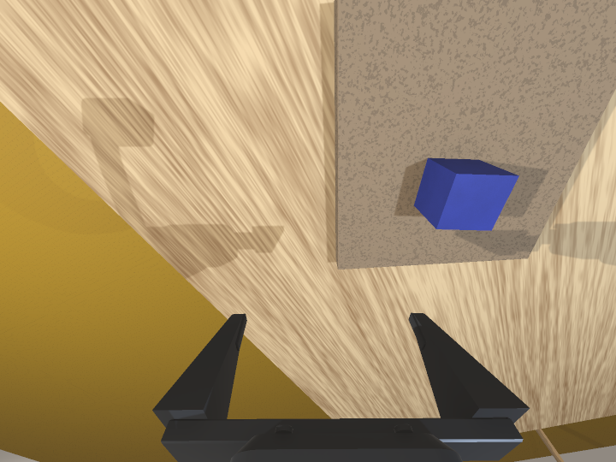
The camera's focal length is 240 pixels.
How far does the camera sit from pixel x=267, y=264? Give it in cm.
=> approx. 31.1 centimeters
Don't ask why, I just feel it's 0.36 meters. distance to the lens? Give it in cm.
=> approx. 31.1 centimeters
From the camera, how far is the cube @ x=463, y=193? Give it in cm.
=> approx. 18.4 centimeters
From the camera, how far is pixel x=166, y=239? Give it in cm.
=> approx. 28.9 centimeters
